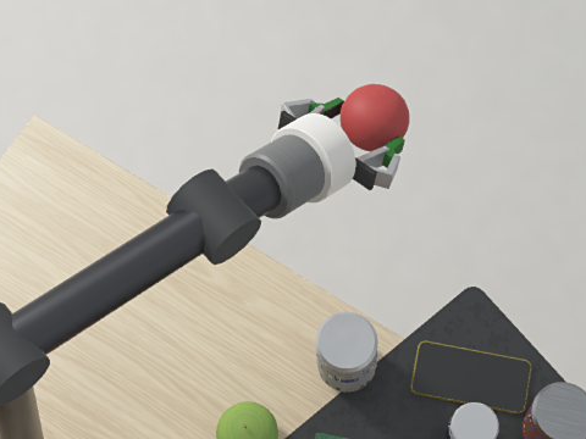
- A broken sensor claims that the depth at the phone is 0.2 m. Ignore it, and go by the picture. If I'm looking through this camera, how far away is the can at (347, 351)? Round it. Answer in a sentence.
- It's about 1.7 m away.
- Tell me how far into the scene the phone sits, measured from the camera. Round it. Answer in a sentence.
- It's 1.8 m away.
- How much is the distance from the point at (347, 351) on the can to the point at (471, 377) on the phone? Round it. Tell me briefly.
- 0.2 m
